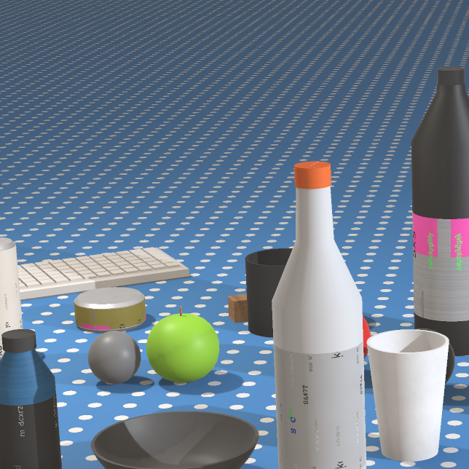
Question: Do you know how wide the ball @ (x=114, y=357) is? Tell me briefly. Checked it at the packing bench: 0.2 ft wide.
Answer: 0.2 ft

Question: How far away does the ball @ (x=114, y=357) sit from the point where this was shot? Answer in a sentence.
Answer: That's 6.6 ft.

